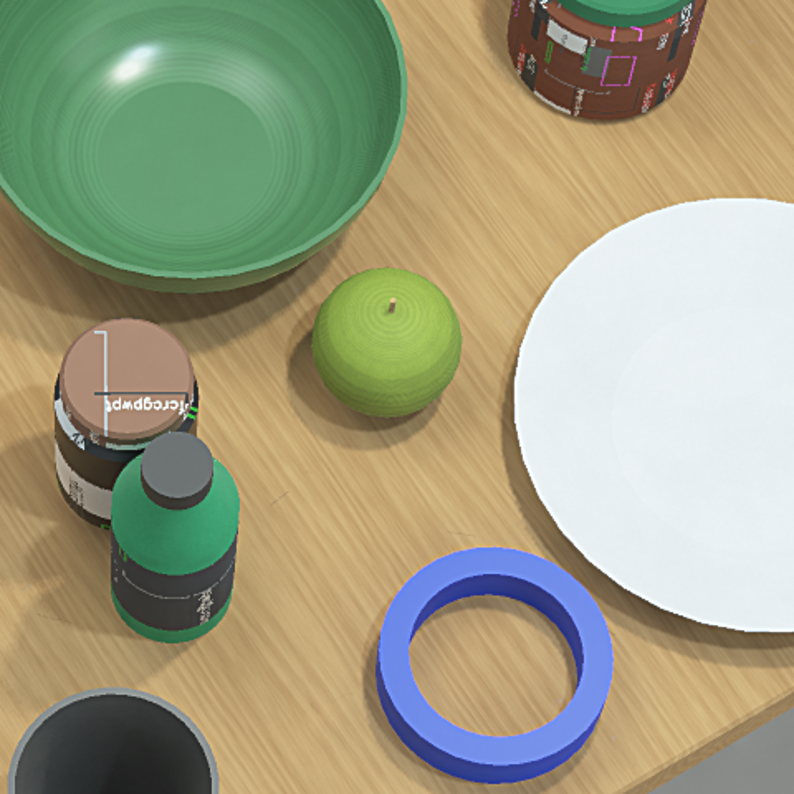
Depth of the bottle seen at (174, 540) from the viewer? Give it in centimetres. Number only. 152
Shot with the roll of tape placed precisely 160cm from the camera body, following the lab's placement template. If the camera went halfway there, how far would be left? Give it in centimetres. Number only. 80
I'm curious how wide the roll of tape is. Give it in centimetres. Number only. 10
